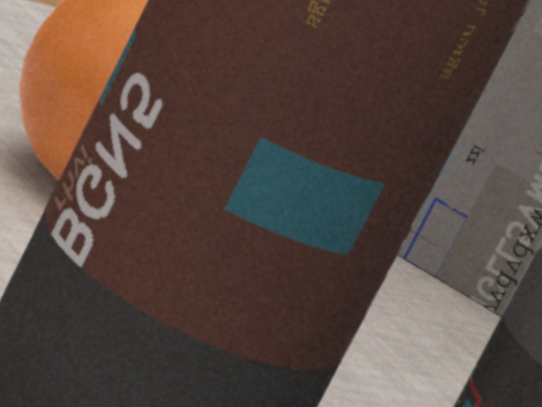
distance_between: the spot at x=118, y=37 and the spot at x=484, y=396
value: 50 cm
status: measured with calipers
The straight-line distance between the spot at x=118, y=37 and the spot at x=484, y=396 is 50 cm.
